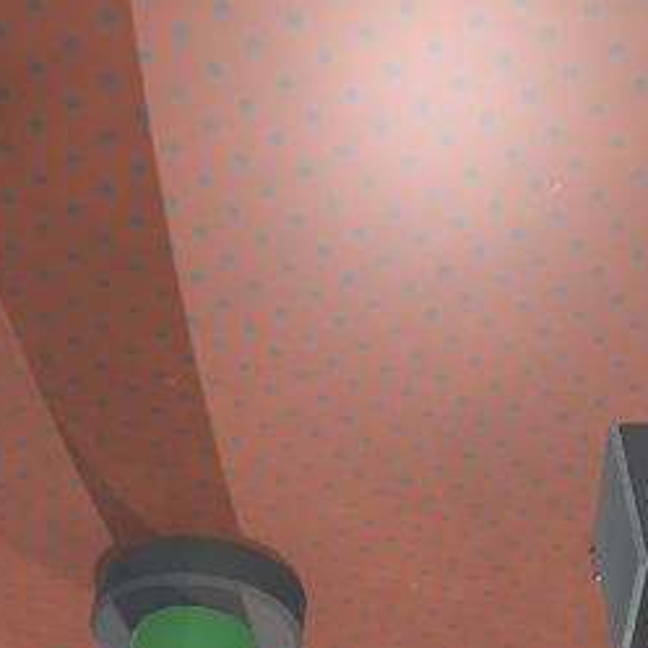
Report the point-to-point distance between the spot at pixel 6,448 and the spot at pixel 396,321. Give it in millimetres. 163
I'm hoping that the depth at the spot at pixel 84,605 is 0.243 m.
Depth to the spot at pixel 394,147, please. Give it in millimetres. 303
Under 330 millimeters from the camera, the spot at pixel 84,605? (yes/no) no
